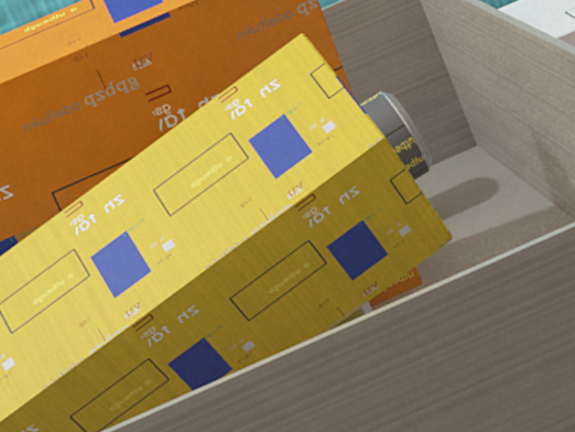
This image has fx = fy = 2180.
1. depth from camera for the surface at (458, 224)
~1215 millimeters
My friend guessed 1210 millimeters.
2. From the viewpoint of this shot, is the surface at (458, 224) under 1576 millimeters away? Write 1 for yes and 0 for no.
1
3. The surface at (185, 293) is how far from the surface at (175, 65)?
~244 millimeters
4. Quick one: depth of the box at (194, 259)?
~832 millimeters
